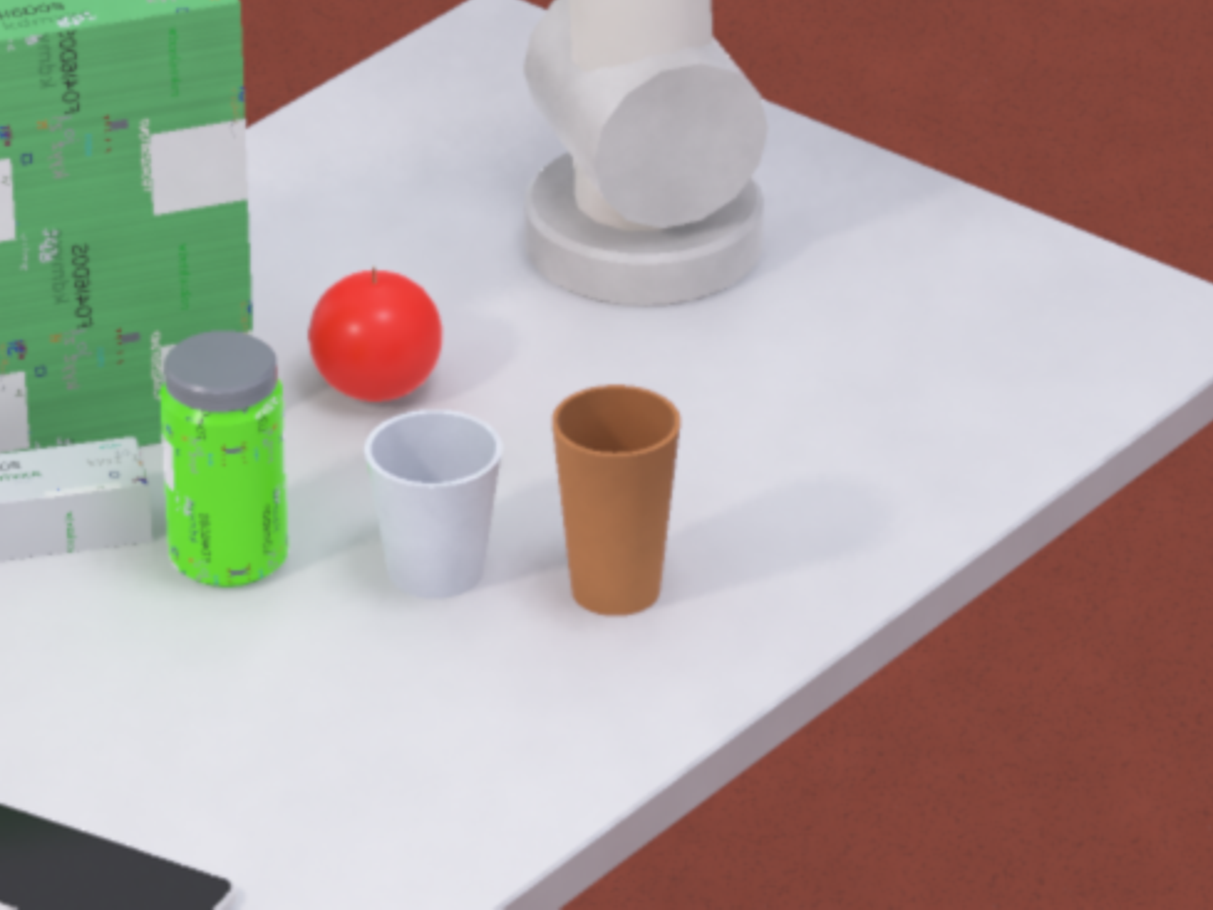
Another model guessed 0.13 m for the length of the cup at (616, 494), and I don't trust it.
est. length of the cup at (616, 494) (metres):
0.12
